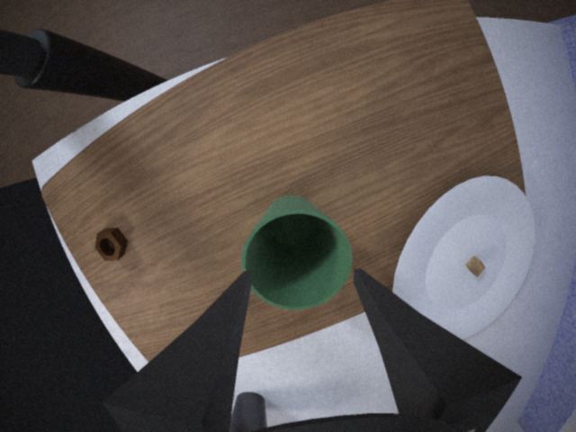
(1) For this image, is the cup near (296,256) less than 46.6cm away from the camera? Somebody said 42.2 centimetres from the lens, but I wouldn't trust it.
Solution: yep
